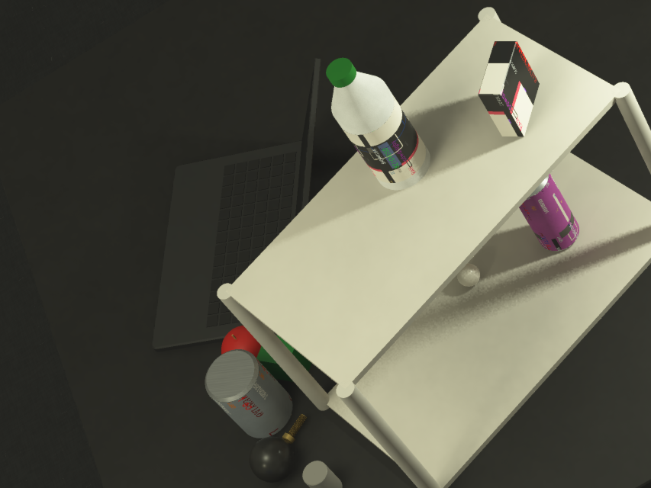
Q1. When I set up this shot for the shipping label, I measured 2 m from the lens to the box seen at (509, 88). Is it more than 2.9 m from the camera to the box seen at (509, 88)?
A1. nope

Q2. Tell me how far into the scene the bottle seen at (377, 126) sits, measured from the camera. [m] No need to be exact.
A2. ~2 m

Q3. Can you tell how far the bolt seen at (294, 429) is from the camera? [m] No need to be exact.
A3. ~2.3 m

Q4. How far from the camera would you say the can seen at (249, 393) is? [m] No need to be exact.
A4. ~2.2 m

